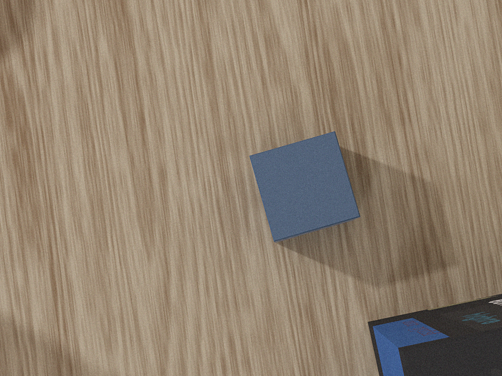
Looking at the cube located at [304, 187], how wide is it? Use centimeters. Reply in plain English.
Probably around 2.6cm.
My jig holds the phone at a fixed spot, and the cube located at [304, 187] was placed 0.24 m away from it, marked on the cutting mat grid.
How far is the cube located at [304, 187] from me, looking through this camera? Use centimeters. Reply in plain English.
It's 24cm away.
